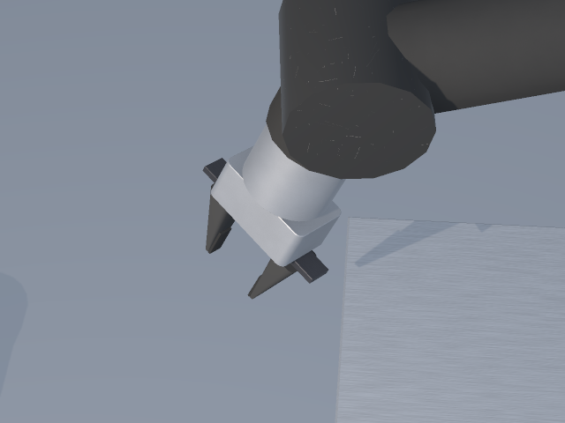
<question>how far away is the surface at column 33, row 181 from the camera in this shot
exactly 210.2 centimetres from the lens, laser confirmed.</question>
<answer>210.2 centimetres.</answer>
